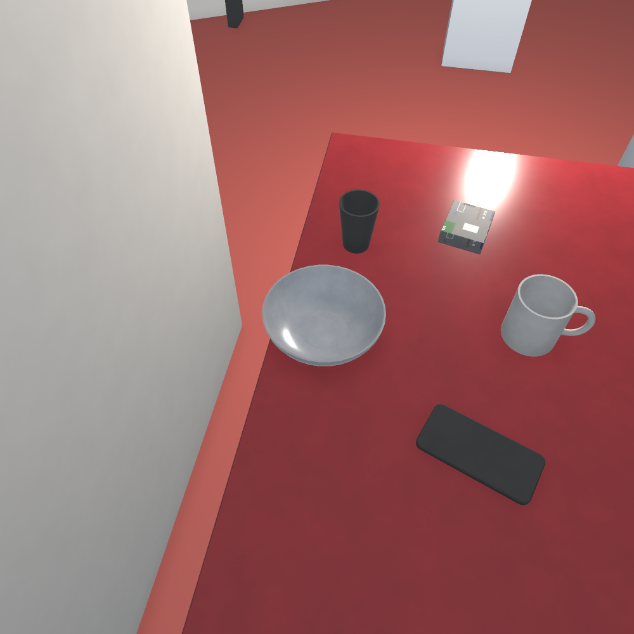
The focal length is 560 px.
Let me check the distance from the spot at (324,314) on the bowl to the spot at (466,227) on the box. Approximately 301 millimetres.
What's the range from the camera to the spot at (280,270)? Approximately 1972 millimetres.
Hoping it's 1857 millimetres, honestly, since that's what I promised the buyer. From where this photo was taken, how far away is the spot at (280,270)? Approximately 1972 millimetres.
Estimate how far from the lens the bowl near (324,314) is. Approximately 876 millimetres.
